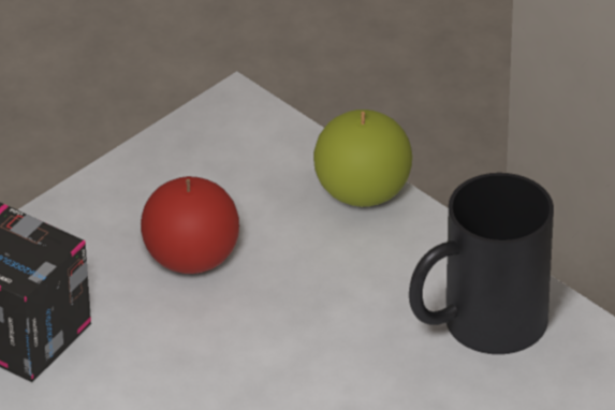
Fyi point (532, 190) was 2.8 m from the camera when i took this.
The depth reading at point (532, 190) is 2.8 m.
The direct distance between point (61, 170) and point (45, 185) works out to 0.04 m.
